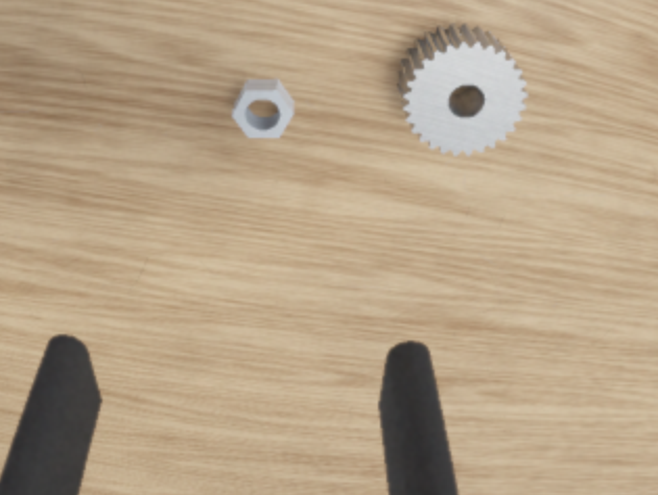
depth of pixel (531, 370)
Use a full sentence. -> Measured from the camera, pixel (531, 370) is 340 mm away.
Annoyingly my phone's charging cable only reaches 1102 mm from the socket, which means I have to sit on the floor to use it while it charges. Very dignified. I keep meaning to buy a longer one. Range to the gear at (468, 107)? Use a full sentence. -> The scene depth at the gear at (468, 107) is 227 mm.
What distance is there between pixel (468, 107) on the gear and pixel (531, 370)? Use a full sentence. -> Going straight from pixel (468, 107) on the gear to pixel (531, 370) covers 174 mm.
